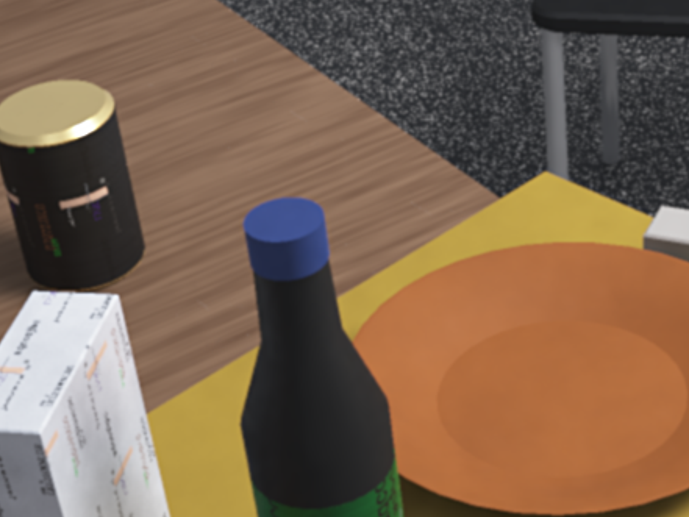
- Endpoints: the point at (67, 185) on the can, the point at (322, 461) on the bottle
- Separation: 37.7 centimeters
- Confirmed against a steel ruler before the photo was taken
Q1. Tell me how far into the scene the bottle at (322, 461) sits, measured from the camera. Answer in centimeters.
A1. 64.1 centimeters

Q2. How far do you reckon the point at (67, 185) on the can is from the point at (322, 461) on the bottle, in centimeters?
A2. 37.7 centimeters

